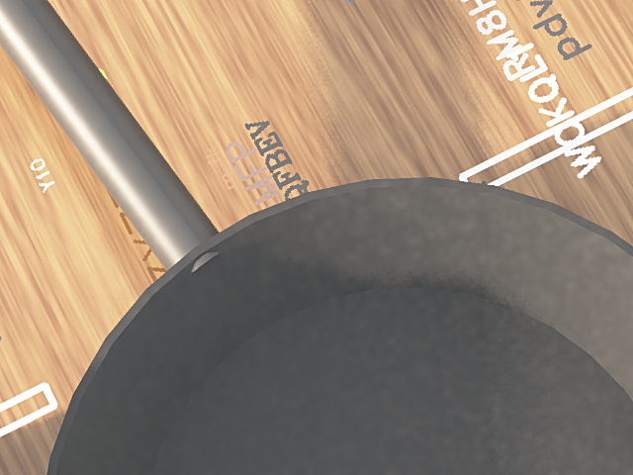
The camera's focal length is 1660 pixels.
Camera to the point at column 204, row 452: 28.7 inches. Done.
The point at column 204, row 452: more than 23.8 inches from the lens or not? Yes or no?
Yes
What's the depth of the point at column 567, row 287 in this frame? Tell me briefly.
The distance from the camera to the point at column 567, row 287 is 28.7 inches.
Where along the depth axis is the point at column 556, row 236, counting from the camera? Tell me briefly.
Measured from the camera, the point at column 556, row 236 is 28.1 inches away.
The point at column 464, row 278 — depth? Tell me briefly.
The distance from the camera to the point at column 464, row 278 is 29.3 inches.
